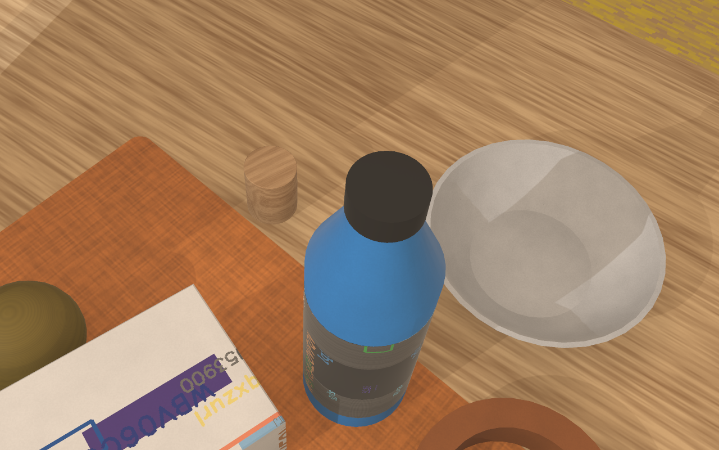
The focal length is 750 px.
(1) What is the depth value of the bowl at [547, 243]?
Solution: 45.4 cm
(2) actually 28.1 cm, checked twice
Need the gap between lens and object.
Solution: 28.1 cm
